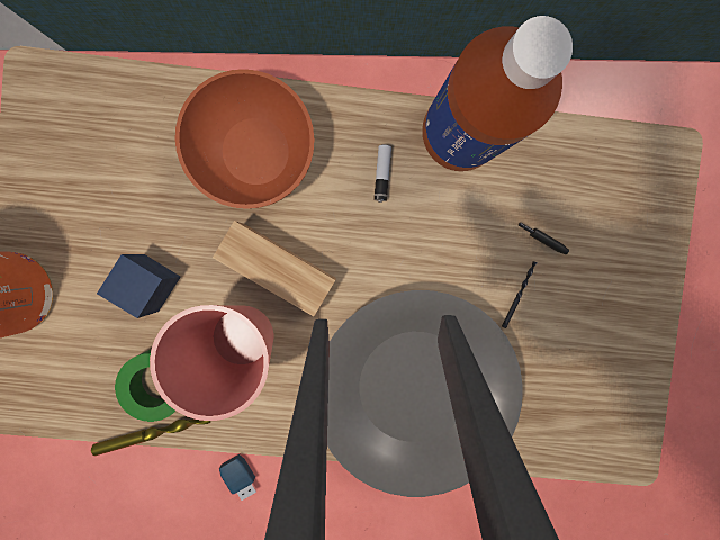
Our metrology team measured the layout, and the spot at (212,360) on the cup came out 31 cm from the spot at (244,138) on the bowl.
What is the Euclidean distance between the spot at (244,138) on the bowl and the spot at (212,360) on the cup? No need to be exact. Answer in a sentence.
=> The stated value is 31 cm.
